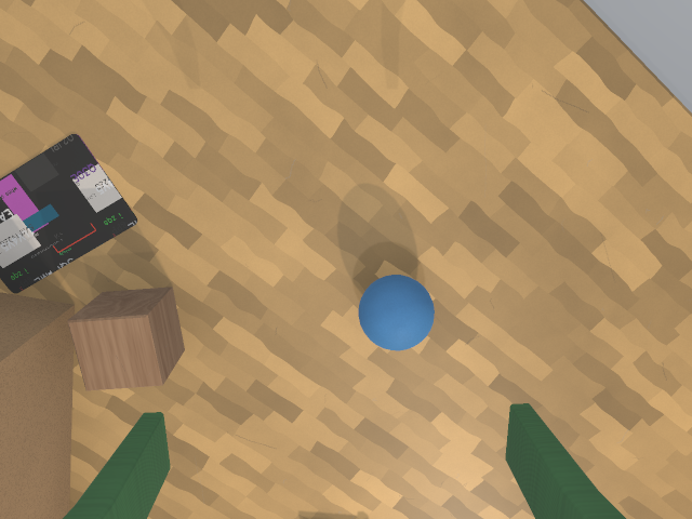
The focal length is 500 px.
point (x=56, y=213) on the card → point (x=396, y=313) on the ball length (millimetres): 186
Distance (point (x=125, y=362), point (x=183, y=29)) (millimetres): 165
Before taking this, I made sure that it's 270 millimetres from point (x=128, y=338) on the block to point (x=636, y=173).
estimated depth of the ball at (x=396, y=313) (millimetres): 240
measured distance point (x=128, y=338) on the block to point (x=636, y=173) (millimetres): 270
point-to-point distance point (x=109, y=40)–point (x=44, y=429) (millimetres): 205
